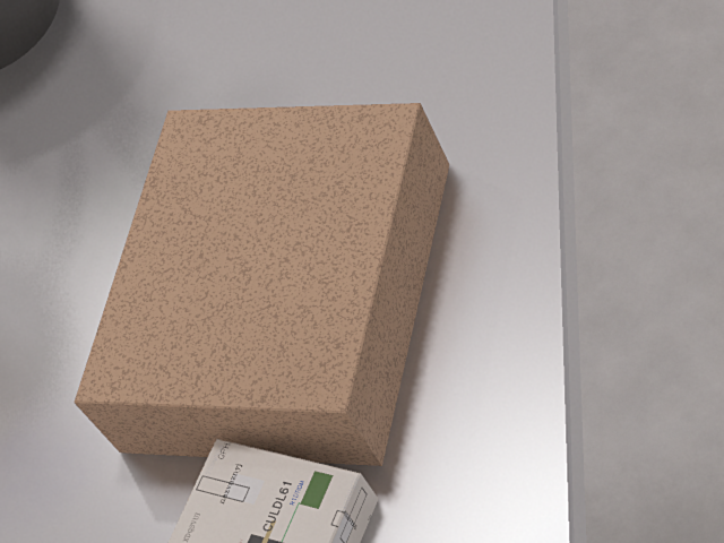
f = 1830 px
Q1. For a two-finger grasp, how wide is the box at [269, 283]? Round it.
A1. Around 15 cm.

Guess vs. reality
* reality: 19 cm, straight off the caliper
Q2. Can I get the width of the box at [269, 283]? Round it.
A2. 19 cm.

